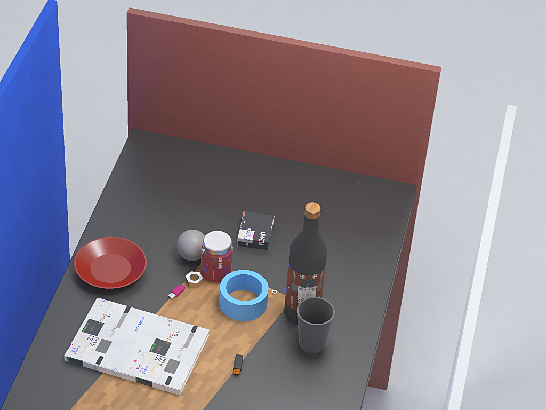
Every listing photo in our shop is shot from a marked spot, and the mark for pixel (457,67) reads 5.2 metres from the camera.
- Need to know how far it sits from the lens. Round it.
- 5.2 metres
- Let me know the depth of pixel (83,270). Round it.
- 3.4 metres
